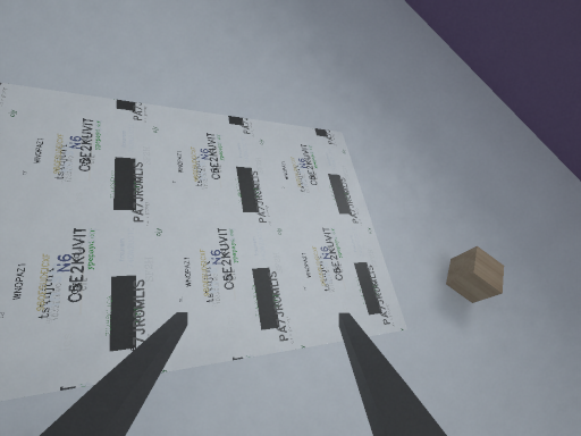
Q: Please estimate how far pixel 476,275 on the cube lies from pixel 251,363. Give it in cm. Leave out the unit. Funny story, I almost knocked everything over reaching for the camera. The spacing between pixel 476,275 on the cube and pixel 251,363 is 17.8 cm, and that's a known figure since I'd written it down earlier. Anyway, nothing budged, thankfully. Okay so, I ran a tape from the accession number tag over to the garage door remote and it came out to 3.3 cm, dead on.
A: 17.8
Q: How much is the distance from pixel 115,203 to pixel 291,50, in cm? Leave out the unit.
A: 24.1
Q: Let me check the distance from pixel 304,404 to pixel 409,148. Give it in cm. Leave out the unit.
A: 26.1
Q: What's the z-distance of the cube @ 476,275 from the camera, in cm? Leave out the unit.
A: 25.5
